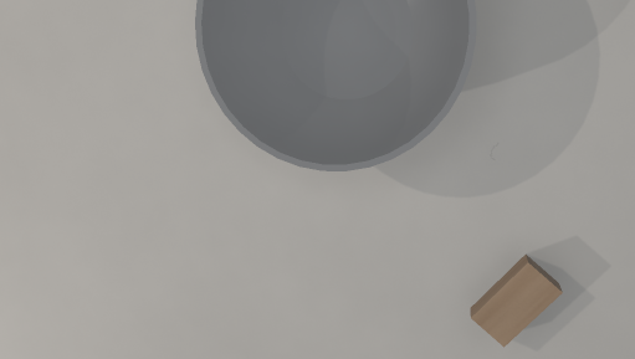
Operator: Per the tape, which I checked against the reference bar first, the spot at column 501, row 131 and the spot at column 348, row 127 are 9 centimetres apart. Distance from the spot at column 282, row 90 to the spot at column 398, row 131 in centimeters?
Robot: 7.6cm
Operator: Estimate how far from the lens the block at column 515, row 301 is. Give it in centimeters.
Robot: 38.5cm
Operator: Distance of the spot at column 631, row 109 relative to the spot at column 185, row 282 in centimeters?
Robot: 30cm
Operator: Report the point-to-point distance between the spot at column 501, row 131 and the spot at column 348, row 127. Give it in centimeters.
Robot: 9cm
